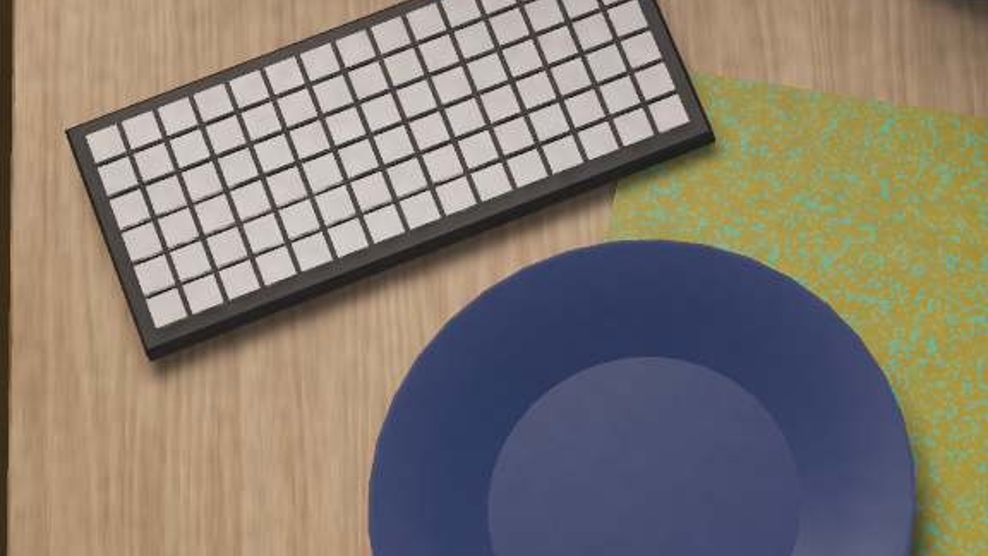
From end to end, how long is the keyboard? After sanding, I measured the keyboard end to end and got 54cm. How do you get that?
Actual size = 54.0 cm (given)
No estimate is needed, so the answer is 54.0 cm.
